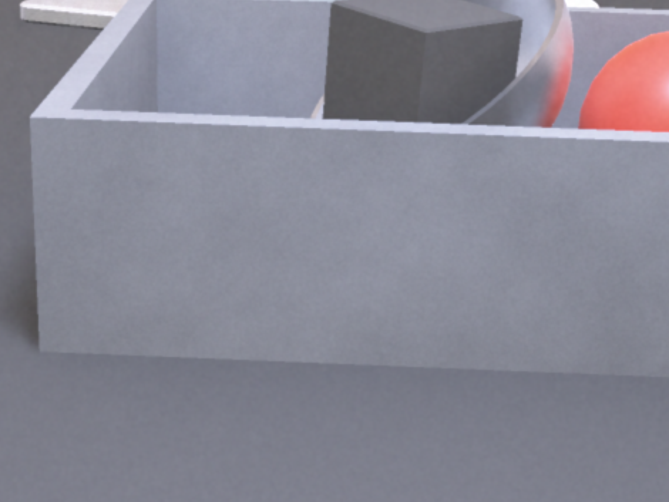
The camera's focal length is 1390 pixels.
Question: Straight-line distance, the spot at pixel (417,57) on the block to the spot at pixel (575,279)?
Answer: 9 centimetres

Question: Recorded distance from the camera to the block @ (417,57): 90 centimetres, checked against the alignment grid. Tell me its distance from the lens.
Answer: 90 centimetres

